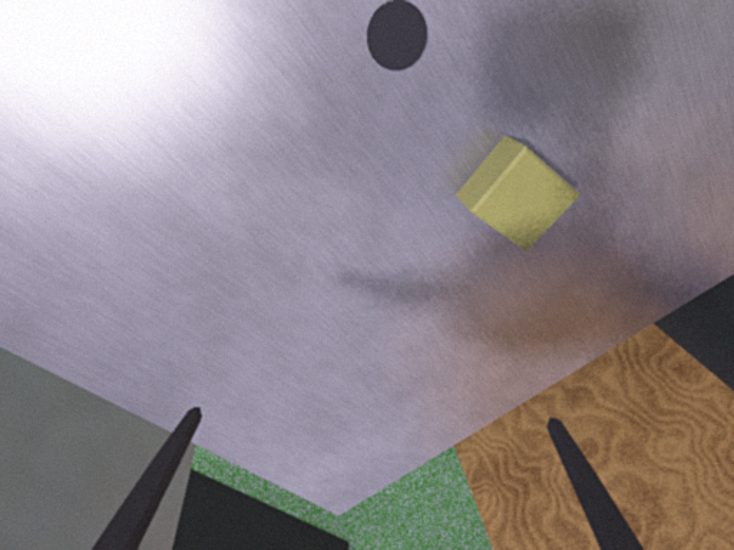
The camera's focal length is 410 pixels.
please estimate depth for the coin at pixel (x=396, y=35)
About 6.5 inches
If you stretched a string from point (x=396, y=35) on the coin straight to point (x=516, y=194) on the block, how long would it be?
About 3.3 inches
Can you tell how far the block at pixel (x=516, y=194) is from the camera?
About 7.3 inches
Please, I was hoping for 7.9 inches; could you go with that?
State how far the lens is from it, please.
About 7.3 inches
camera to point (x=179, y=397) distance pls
About 9.8 inches
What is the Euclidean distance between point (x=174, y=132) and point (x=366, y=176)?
About 3.3 inches
